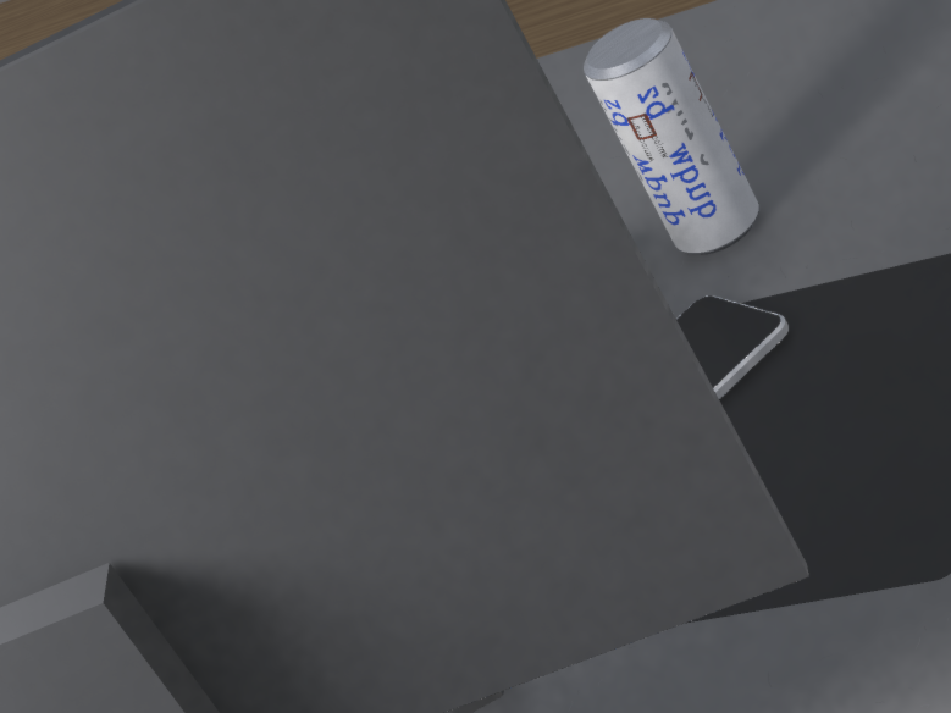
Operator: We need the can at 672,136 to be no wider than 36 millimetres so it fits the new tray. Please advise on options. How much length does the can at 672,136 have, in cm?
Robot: 14 centimeters
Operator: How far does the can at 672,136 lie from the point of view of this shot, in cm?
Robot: 146.2 centimeters
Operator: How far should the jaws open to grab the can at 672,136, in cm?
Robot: 5.2 centimeters
